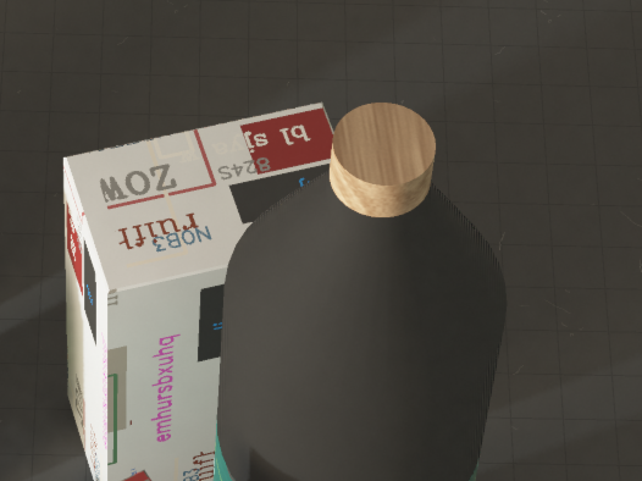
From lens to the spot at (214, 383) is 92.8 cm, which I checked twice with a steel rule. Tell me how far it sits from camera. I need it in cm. 92.8 cm
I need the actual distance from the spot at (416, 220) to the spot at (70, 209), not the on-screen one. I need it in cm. 17.7 cm
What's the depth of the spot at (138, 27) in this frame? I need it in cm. 109.2 cm
